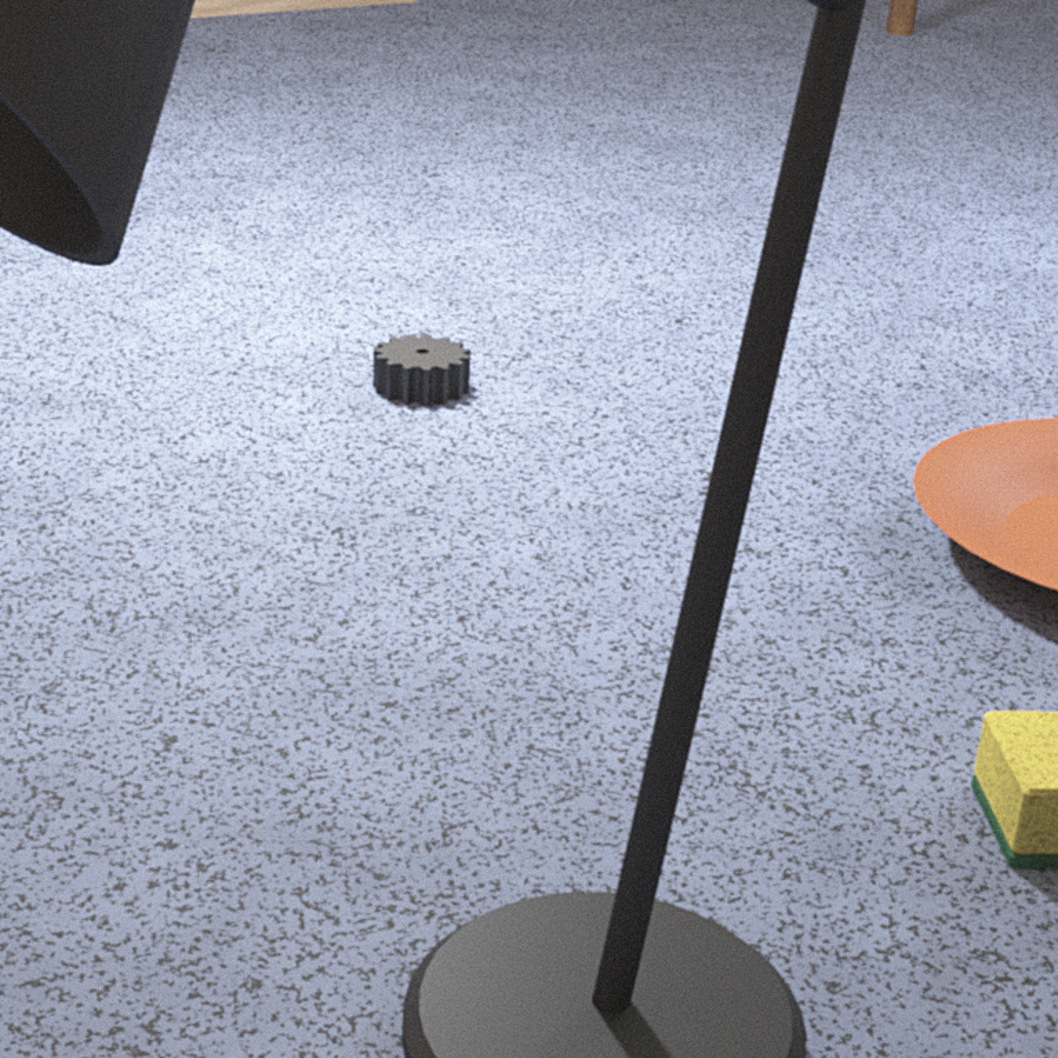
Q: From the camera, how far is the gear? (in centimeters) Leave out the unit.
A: 103.2
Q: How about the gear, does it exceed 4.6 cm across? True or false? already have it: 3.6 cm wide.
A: false
